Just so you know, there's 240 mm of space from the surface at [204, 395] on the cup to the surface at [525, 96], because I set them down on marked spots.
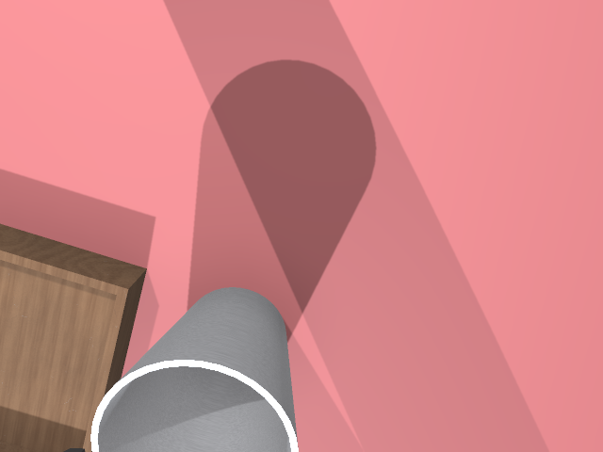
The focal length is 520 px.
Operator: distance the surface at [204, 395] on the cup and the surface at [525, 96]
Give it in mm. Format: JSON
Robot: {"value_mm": 240}
